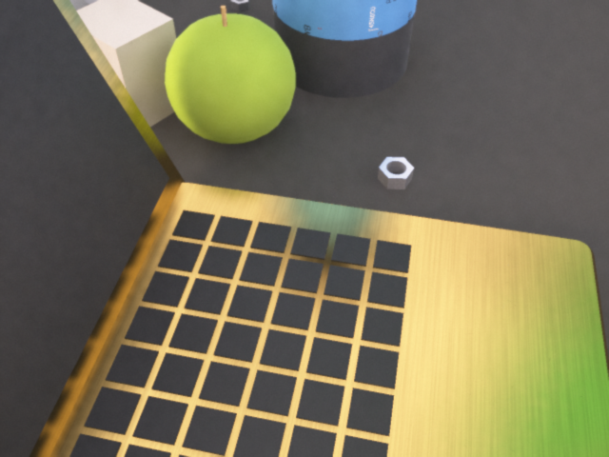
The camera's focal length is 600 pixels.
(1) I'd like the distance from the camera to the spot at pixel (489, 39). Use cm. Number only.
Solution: 41.8
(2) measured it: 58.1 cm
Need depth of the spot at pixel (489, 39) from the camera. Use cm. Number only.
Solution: 58.1
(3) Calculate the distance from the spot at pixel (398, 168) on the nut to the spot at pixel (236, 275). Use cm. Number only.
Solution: 15.8
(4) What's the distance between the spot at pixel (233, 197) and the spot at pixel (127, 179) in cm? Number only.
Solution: 7.7
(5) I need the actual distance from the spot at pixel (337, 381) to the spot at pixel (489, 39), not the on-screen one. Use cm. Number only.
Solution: 39.9
